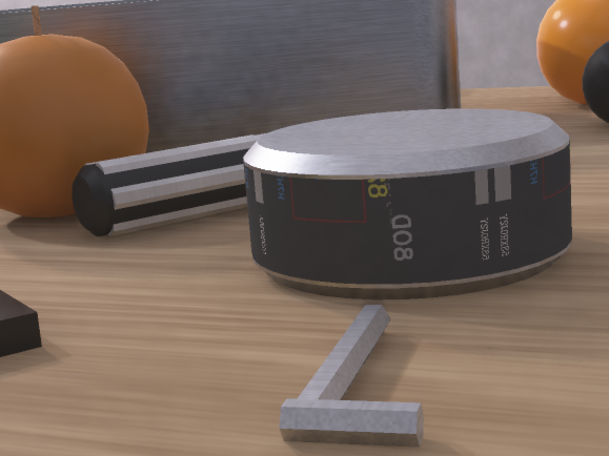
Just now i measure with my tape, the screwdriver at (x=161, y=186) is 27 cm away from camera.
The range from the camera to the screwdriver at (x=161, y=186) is 27 cm.
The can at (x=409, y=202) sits 19.5 cm from the camera.
